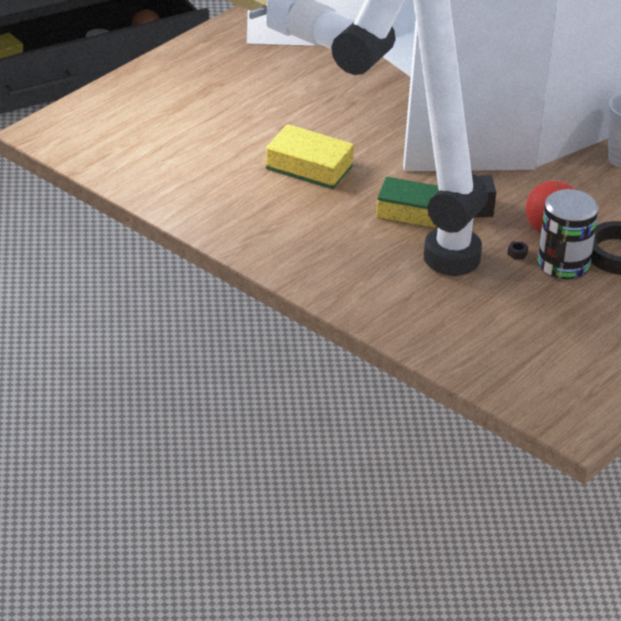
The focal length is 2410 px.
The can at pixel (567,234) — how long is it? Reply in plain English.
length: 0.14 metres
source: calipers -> 0.14 metres, going by the figure you gave.
